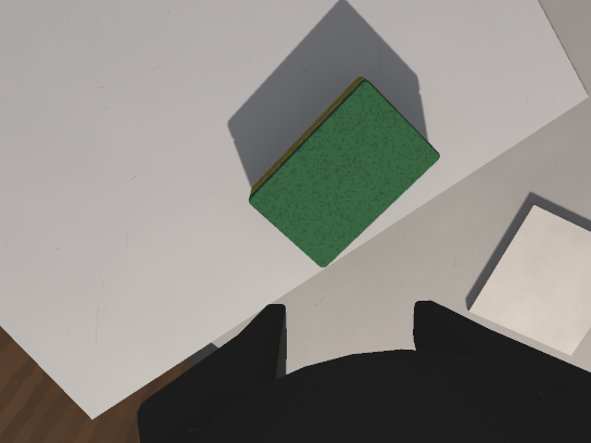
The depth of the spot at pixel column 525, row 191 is 38 centimeters.
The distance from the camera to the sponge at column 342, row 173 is 34 centimeters.
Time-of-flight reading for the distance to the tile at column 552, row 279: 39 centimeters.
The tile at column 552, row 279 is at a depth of 39 centimeters.
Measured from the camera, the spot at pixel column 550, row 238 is 38 centimeters away.
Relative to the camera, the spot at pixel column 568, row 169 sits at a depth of 37 centimeters.
